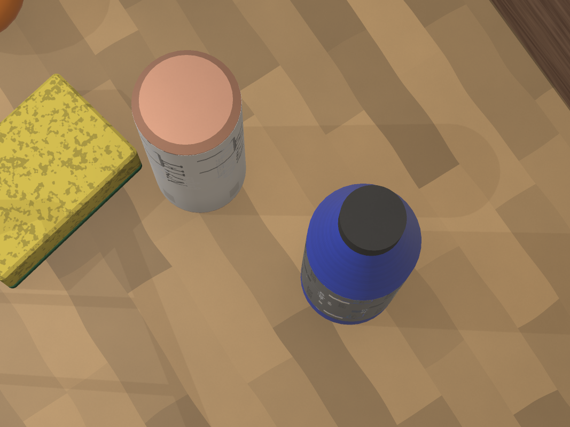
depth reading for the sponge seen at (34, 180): 65.7 centimeters.
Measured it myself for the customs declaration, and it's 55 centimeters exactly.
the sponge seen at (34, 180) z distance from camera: 55 centimeters.
